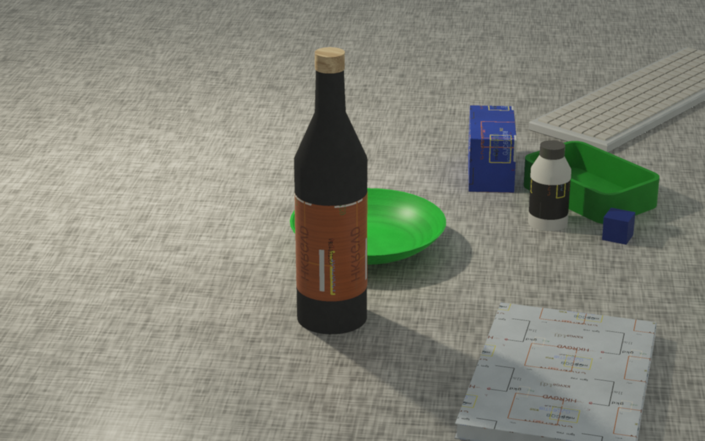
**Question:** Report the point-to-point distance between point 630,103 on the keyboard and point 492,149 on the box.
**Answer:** Somewhere around 0.36 m.

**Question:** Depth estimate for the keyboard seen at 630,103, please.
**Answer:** I'd estimate 2.12 m.

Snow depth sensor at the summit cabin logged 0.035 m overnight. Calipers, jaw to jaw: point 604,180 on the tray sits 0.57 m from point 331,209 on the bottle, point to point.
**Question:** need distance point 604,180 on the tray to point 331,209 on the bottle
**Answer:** Straight line: 0.57 m.

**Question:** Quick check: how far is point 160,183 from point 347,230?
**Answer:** I get 0.5 m.

